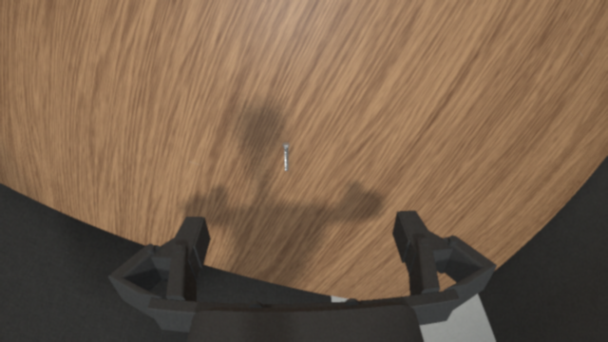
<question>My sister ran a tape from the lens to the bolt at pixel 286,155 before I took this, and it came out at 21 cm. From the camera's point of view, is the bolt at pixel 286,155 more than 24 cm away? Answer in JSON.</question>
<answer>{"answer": false}</answer>
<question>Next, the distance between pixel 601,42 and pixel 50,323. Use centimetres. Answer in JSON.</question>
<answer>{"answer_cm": 77}</answer>
